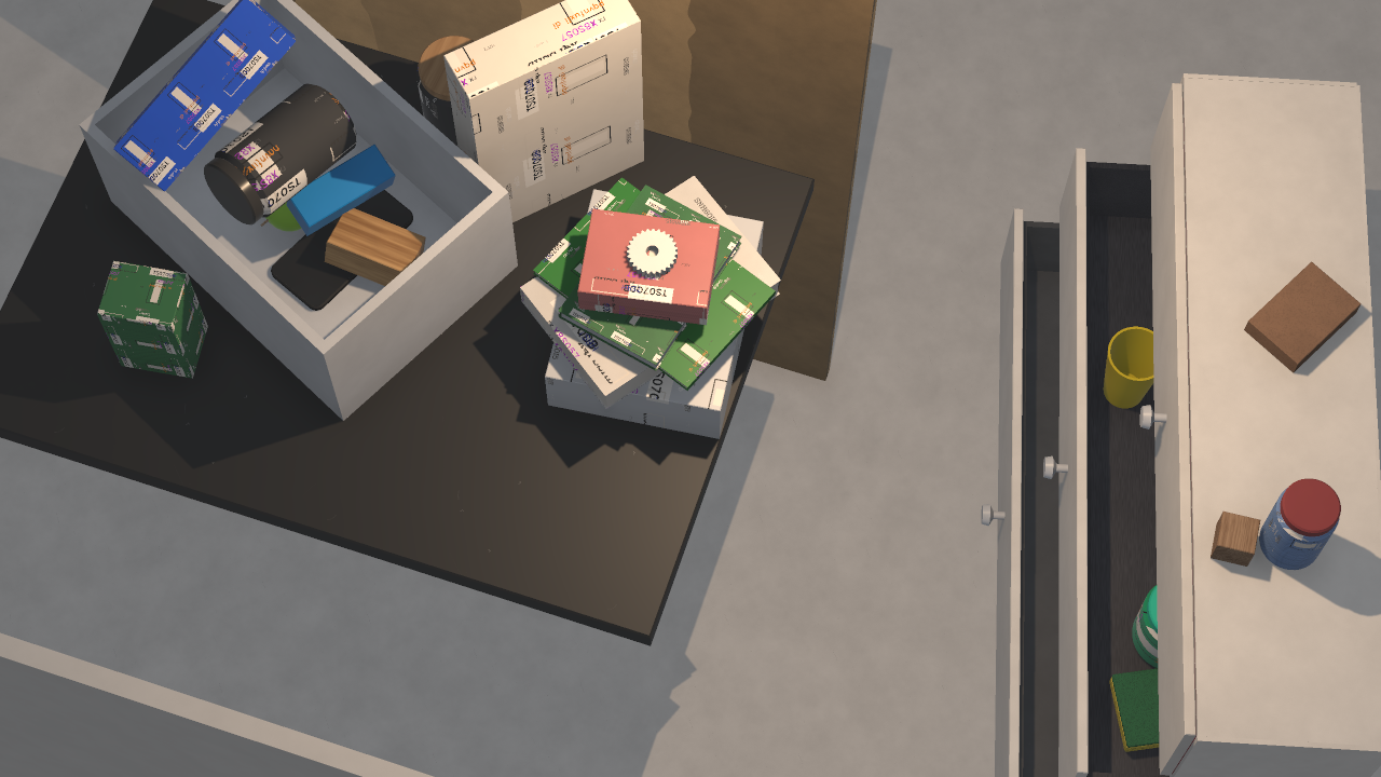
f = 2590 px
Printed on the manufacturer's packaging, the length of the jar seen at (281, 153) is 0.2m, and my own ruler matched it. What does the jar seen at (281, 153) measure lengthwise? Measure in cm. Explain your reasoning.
True span = 20.0 cm (as stated)
So the length is 20.0 cm.
